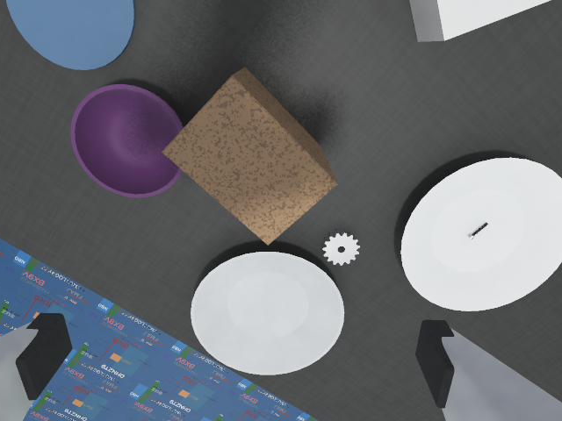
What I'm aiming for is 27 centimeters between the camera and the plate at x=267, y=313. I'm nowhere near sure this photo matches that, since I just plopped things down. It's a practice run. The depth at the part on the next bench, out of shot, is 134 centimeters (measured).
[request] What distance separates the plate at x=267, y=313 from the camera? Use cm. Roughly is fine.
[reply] ~37 centimeters.
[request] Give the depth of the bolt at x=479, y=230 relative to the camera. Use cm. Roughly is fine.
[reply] ~33 centimeters.
